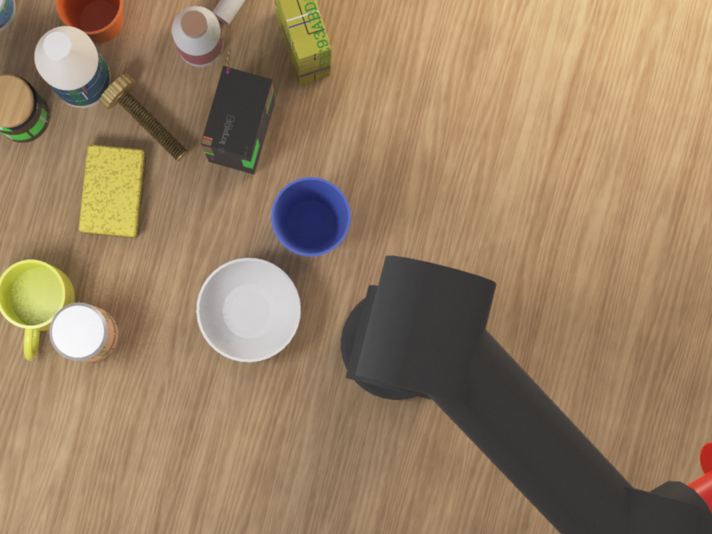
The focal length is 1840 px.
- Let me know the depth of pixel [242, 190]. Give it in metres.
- 2.2 meters
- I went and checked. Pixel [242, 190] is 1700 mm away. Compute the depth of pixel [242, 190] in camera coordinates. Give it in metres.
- 1.7 meters
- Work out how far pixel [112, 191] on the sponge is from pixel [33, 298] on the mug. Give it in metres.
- 0.12 meters
